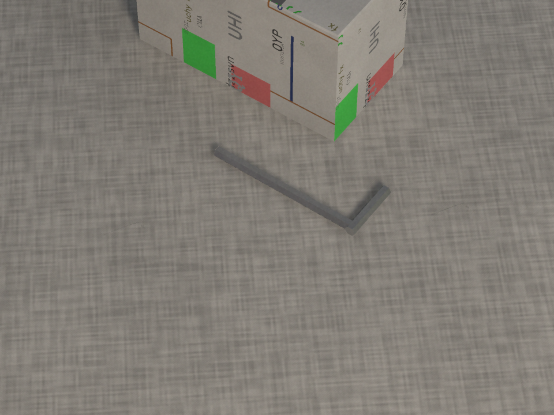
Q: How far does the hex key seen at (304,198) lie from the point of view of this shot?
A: 86.7 centimetres
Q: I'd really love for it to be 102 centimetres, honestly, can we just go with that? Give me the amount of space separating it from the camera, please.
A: 86.7 centimetres
